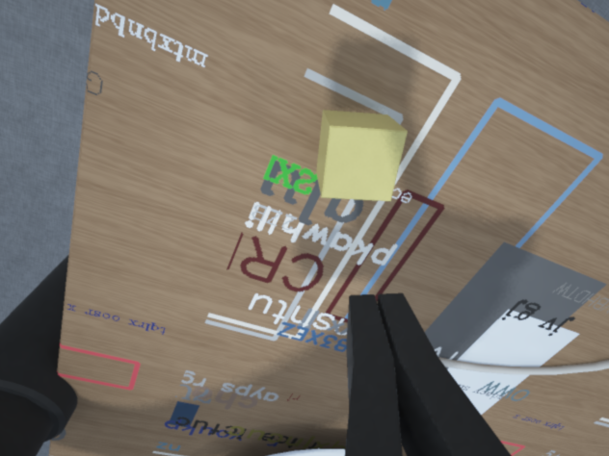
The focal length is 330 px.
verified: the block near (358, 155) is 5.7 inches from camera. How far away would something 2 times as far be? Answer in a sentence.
It works out to 11.4 inches.

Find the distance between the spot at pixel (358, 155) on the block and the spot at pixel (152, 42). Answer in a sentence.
The direct distance between the spot at pixel (358, 155) on the block and the spot at pixel (152, 42) works out to 4.2 inches.

